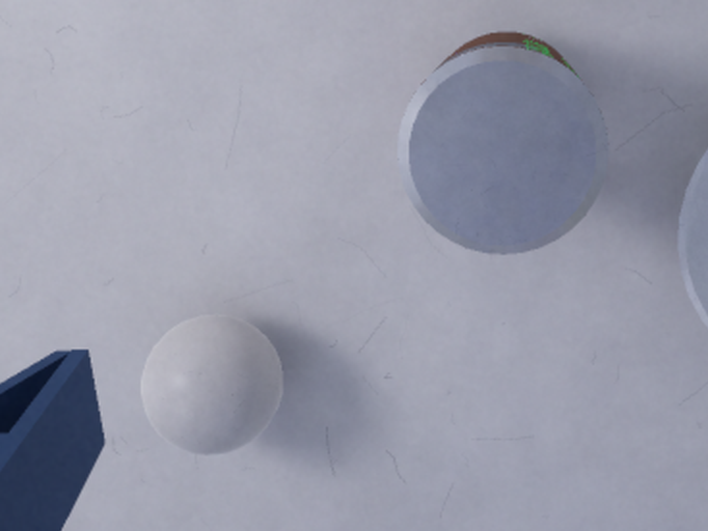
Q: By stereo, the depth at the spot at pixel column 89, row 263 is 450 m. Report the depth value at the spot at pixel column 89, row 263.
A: I think there's been a mix-up: it looks like 450 millimetres, not 450 m.
